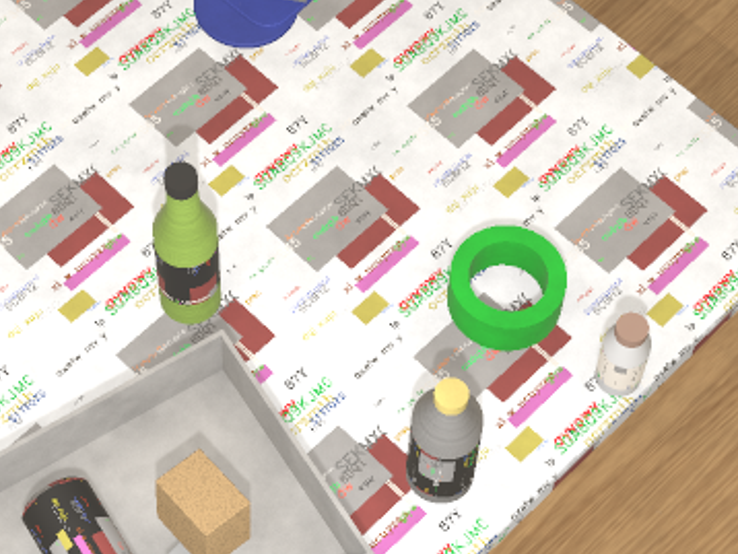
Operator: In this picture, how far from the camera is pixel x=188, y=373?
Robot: About 2.08 metres.
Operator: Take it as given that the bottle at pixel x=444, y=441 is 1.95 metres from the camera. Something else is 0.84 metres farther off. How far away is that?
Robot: 2.79 metres.
